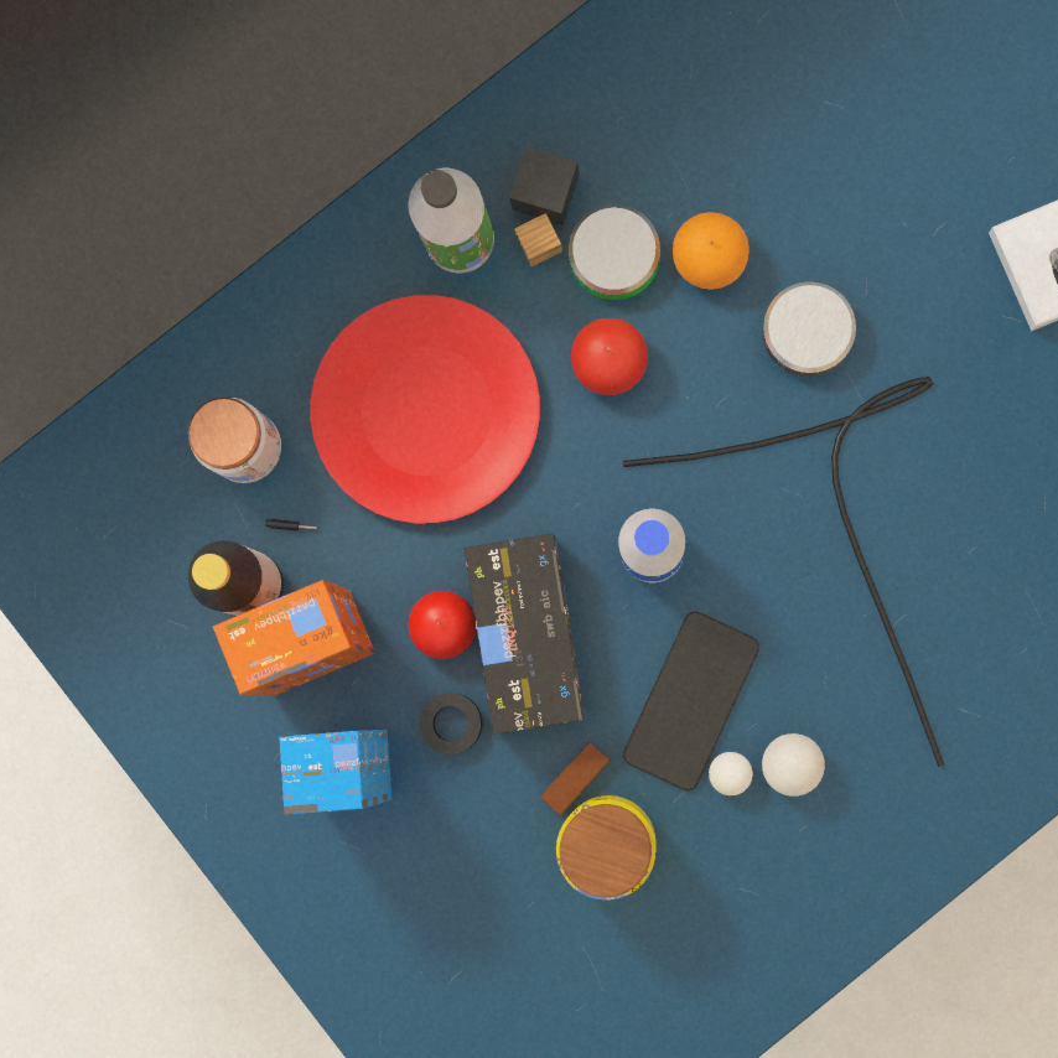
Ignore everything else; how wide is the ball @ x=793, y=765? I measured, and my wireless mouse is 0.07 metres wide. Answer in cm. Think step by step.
Depth ≈ 199.7 cm
Endpoints: (771, 742), (815, 786)
Size in pixels = √((815 − 771)² + (786 − 742)²) = 62 px
Focal length ≈ 2220 px
Physical size = depth × size in pixels / focal length = 199.7 × 62 / 2220 = 5.6 cm
